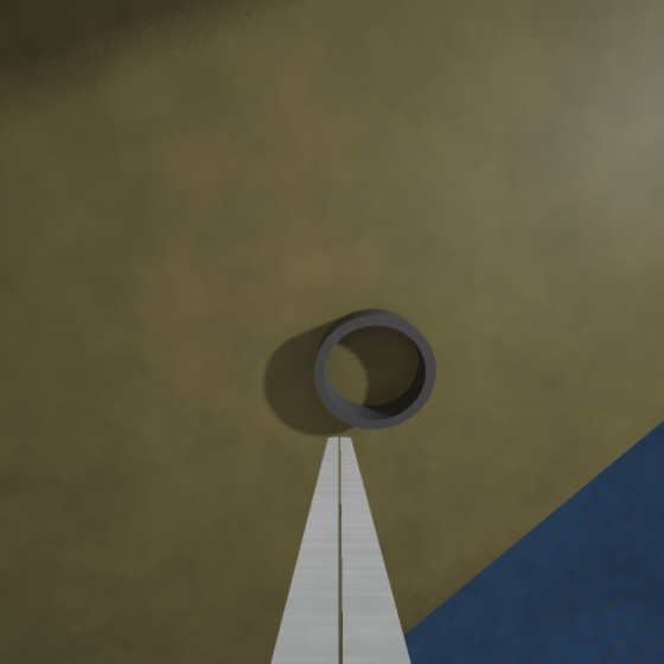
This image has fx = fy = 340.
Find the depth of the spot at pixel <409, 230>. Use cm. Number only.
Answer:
24.8
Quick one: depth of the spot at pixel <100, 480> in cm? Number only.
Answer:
30.7
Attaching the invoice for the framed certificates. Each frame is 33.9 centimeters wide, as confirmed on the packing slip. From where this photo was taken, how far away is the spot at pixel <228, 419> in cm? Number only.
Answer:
28.9
